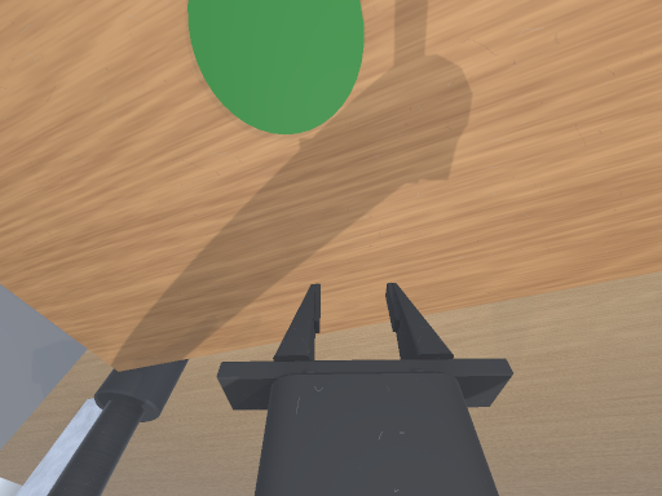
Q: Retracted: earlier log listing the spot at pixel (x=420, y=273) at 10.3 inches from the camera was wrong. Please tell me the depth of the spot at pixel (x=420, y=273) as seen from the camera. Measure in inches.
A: 10 inches
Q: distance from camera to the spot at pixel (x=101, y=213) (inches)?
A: 9.5 inches
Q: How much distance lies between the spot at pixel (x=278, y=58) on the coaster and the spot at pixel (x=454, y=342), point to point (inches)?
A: 52 inches
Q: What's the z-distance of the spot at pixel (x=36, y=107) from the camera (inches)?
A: 7.7 inches
